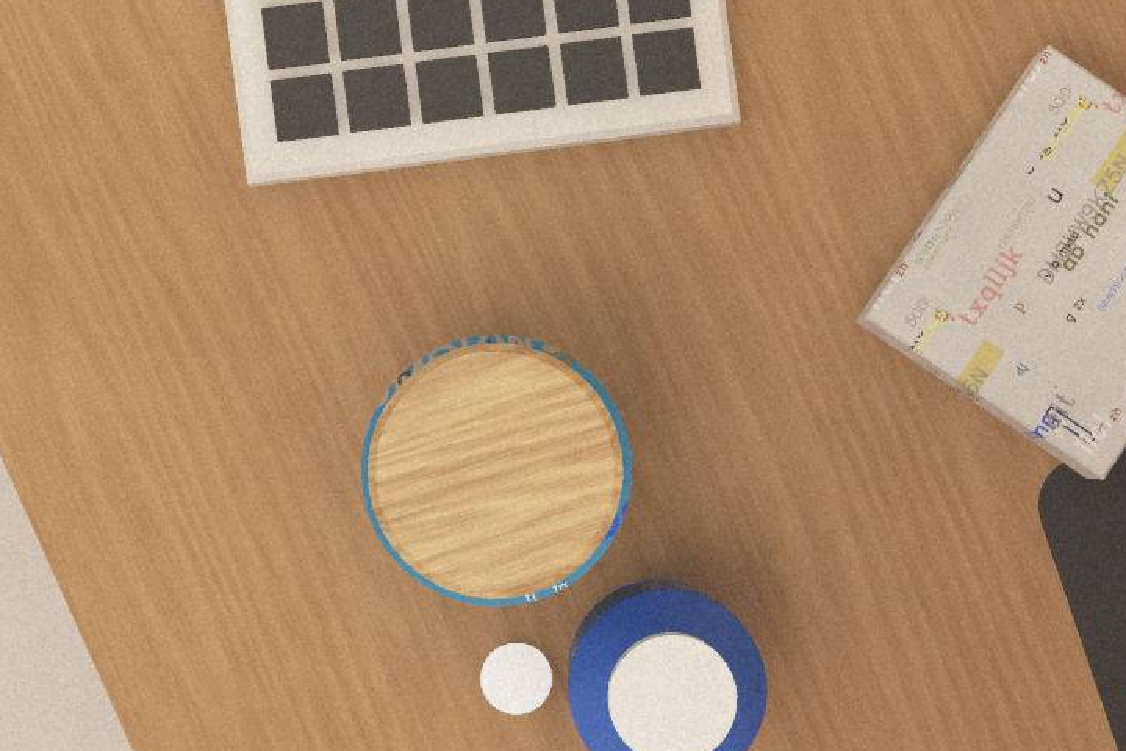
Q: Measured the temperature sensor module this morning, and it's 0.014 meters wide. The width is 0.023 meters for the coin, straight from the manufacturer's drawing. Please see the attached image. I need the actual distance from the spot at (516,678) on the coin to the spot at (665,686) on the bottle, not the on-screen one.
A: 0.124 meters
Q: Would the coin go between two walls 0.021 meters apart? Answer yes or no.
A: no
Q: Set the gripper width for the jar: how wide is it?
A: 0.077 meters
